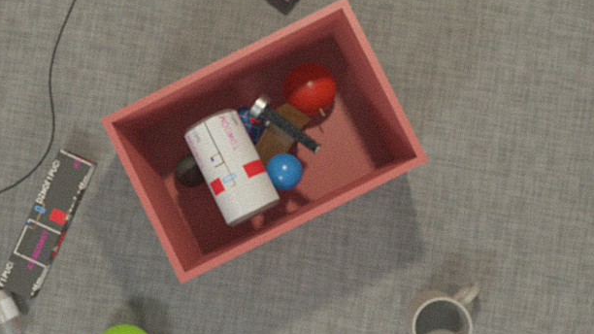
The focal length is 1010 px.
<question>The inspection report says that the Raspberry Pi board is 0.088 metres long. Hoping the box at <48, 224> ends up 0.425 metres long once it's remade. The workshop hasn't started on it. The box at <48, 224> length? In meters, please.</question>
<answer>Approx. 0.19 metres</answer>
